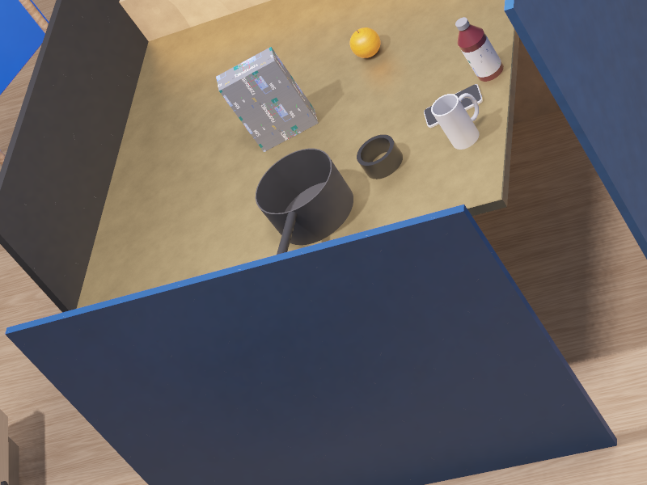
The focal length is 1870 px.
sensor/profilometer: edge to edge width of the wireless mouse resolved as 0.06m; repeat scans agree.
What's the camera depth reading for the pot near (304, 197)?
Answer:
roughly 4.41m
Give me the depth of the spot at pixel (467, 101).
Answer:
roughly 4.34m
